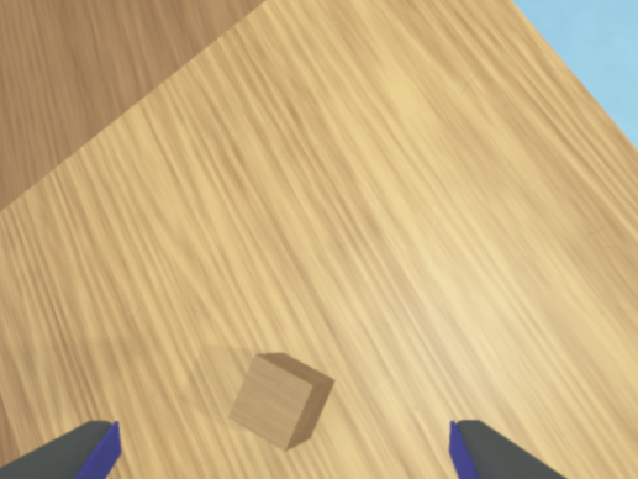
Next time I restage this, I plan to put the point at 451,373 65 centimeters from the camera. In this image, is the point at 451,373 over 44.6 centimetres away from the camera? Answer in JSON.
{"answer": false}

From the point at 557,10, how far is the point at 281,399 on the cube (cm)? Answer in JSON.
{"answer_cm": 104.2}

